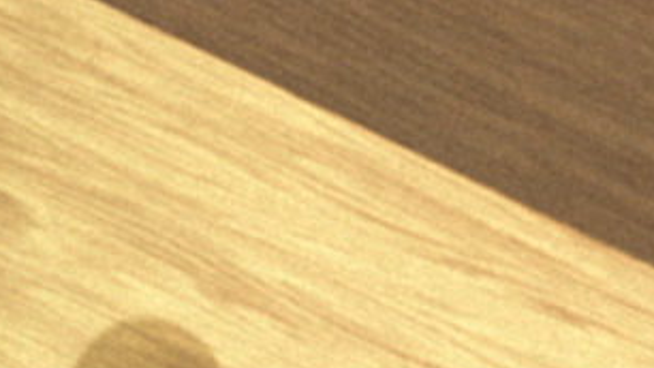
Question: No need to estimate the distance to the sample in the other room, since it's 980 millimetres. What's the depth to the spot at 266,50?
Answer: 1380 millimetres

